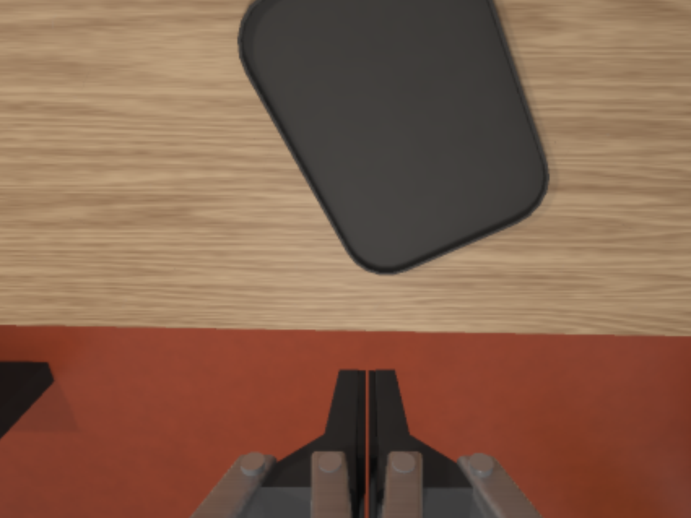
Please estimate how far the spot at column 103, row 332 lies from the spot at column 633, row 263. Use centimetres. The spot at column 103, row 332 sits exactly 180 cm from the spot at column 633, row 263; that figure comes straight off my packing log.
180 centimetres
